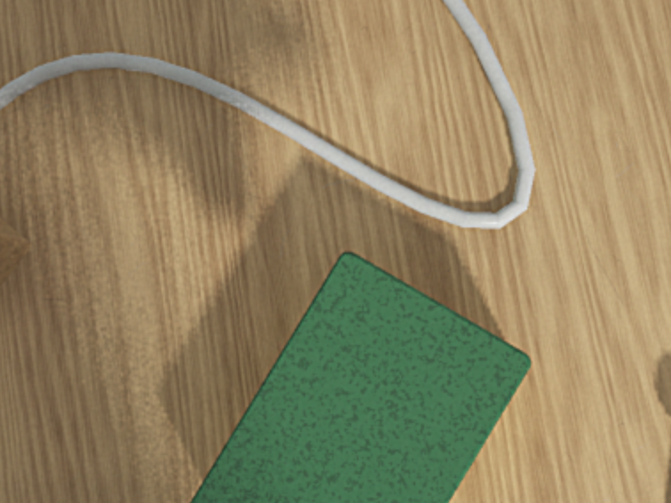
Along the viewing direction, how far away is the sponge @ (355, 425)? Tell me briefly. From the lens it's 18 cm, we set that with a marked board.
18 cm.
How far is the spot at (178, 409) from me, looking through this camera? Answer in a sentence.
The depth is 22.6 cm.
